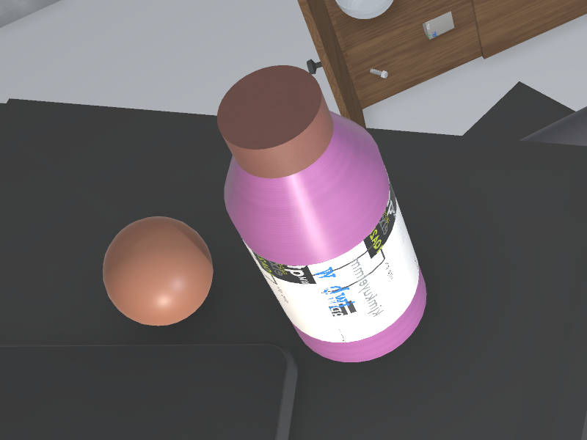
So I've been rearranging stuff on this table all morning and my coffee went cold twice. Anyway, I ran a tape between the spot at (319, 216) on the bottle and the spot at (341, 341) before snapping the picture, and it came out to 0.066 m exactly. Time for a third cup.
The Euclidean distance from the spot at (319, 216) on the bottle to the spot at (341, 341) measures 0.066 m.
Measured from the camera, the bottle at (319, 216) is 0.285 m away.
